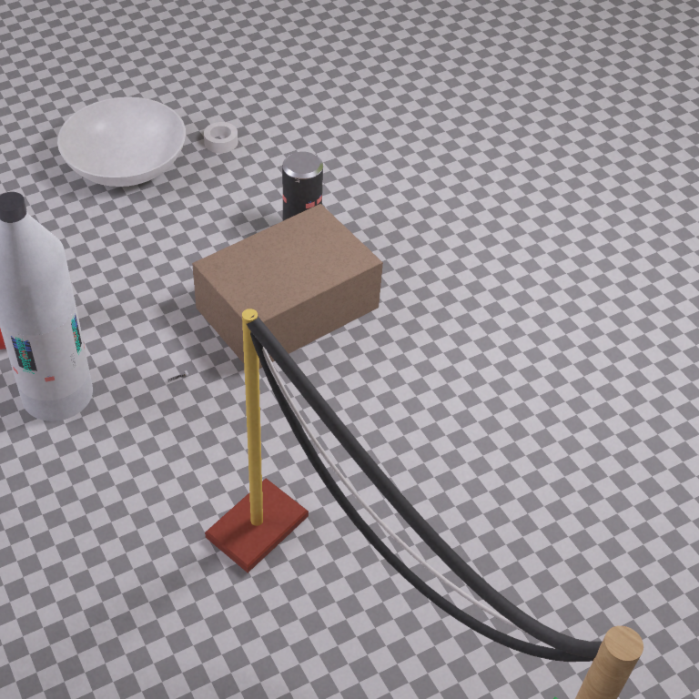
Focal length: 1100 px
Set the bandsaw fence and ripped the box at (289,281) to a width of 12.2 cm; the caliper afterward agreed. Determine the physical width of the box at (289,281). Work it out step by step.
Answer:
Real span = 12.2 cm (as stated)
So the width is 12.2 cm.
